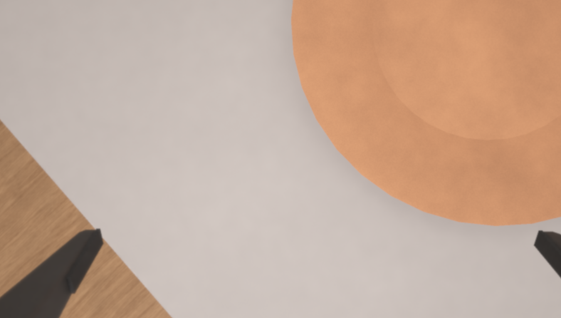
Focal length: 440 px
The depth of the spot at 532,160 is 29 cm.
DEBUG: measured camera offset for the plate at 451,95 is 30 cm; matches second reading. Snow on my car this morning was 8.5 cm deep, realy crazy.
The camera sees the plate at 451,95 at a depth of 30 cm.
